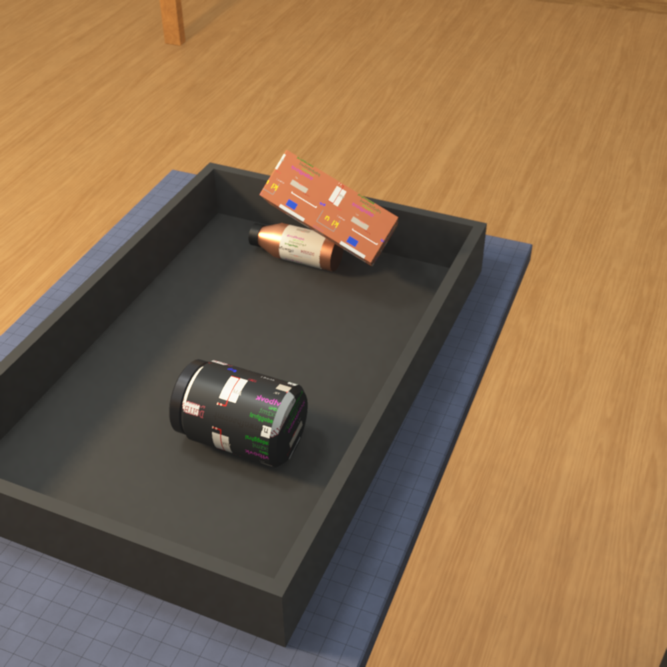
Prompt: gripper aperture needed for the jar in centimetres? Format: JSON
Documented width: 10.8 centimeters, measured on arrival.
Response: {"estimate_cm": 10.8}

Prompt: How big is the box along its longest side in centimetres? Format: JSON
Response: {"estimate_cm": 20.1}

